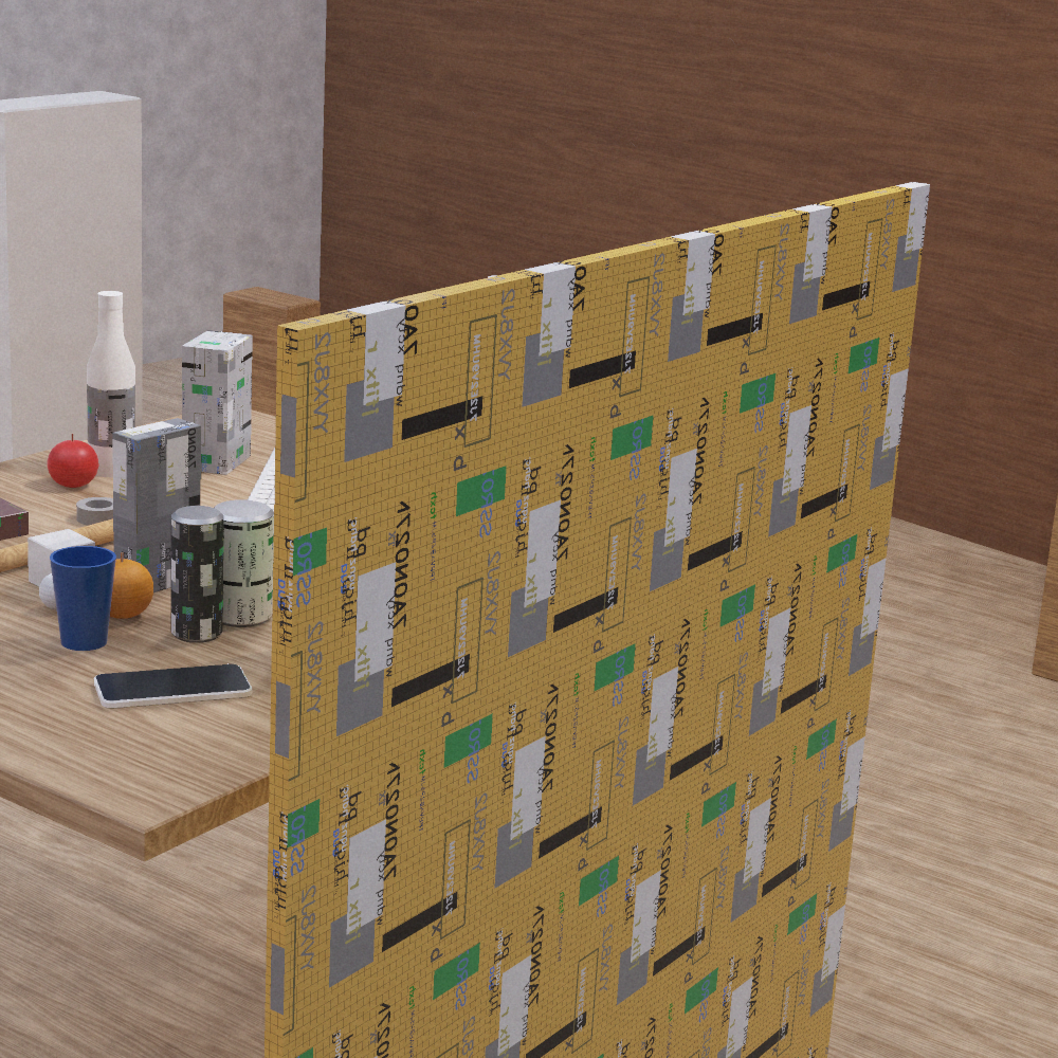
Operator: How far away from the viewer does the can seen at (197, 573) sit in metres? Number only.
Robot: 2.14
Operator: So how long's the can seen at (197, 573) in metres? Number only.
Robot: 0.14
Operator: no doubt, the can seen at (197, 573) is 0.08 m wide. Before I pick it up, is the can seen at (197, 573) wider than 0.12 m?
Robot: No
